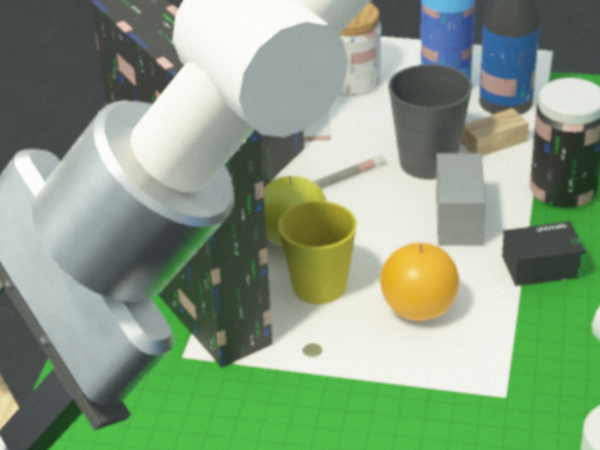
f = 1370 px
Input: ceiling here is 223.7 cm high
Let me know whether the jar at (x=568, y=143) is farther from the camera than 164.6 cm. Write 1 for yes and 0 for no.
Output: 0
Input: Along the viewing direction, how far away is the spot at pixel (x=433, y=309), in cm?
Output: roughly 124.9 cm
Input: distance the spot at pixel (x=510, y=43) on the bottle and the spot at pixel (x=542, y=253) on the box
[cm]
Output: roughly 29.5 cm
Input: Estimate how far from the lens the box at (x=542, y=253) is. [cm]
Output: roughly 130 cm
